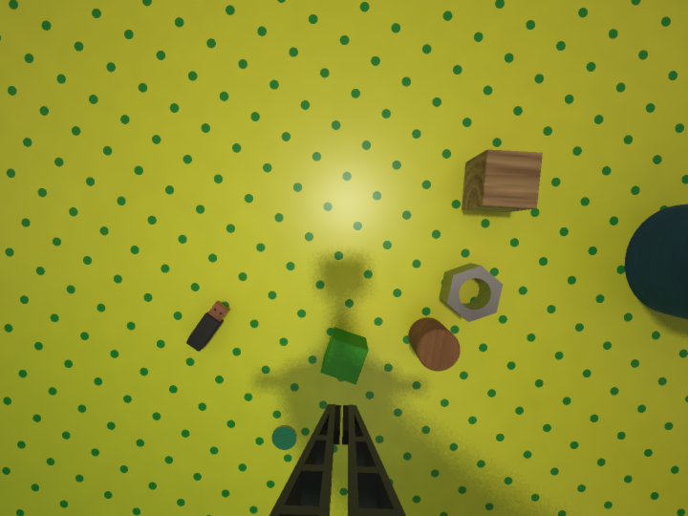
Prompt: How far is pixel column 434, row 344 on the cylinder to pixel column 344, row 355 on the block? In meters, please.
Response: About 0.066 m.

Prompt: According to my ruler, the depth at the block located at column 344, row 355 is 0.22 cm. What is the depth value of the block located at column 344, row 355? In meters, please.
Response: It looks closer to 0.224 m, so I'd double-check that 0.22 cm.

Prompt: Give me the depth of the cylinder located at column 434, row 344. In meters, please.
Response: About 0.218 m.

